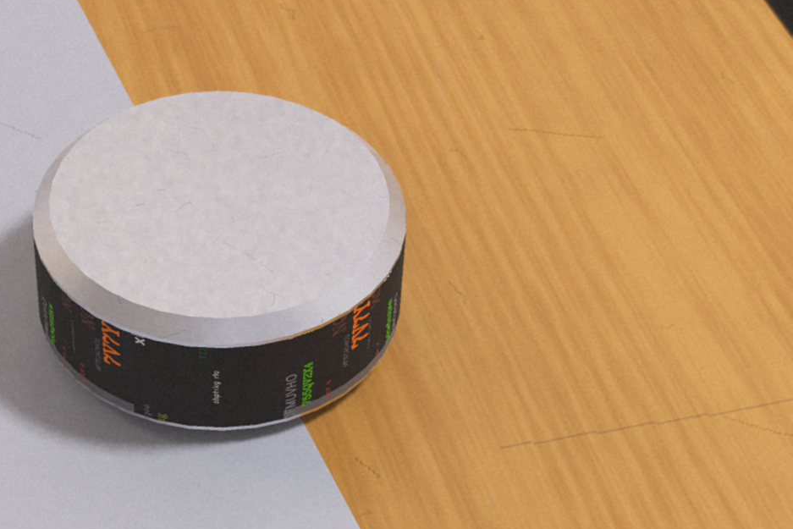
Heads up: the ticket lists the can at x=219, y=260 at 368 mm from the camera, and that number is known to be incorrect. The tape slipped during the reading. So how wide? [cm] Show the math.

Distance from the camera ≈ 48.1 cm
Opposite edges: (35, 260), (403, 260)
Span in pixels = 403 - 35 = 368 px
Focal length ≈ 2160 px
Real span = distance from the camera · span in pixels / focal length = 48.1 · 368 / 2160 = 8.2 cm
